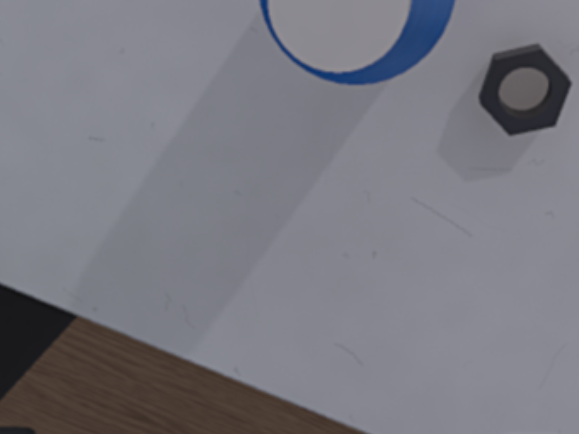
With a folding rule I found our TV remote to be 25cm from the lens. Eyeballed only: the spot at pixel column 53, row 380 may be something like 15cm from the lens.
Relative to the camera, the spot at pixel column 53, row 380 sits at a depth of 131cm.
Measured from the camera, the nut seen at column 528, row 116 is 31cm away.
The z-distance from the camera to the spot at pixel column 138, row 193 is 36cm.
